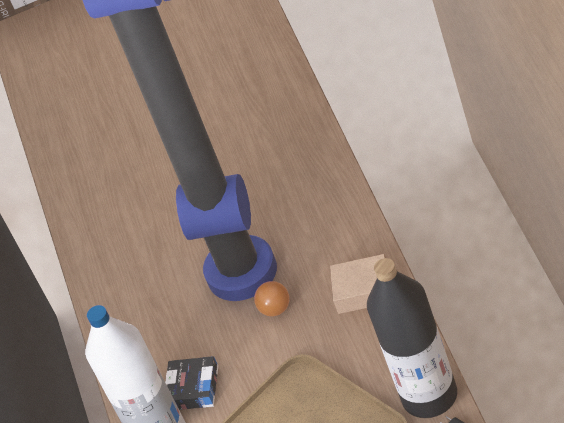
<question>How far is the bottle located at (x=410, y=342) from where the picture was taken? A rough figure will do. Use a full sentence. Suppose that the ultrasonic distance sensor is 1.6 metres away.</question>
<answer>The camera depth at the bottle located at (x=410, y=342) is 3 metres.</answer>
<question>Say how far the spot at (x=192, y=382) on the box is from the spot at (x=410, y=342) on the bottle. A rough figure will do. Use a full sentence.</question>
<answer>A straight line from the spot at (x=192, y=382) on the box to the spot at (x=410, y=342) on the bottle would be 0.4 metres long.</answer>
